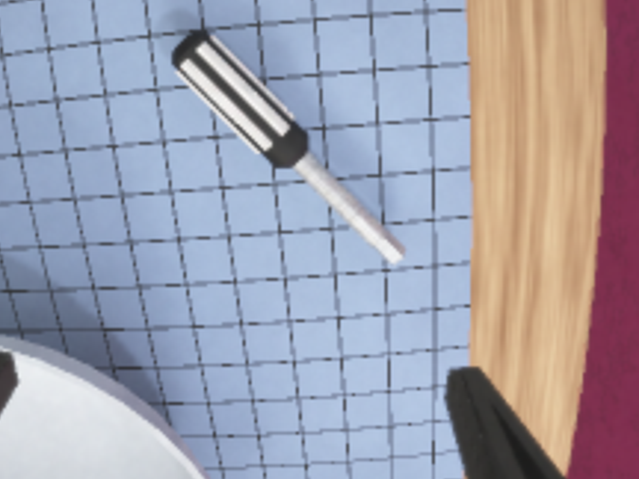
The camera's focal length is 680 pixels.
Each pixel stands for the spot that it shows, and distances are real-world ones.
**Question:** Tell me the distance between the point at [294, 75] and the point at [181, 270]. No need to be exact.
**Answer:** 8 cm

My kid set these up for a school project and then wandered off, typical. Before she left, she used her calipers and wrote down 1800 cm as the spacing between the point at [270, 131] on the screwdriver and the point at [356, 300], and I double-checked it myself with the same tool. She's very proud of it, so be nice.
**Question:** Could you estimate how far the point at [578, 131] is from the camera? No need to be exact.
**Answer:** 22 cm

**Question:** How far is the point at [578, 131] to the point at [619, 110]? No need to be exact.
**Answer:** 67 cm

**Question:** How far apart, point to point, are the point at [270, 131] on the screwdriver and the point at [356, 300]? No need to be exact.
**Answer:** That 1800 cm doesn't fit this picture. I'd estimate 7 cm.

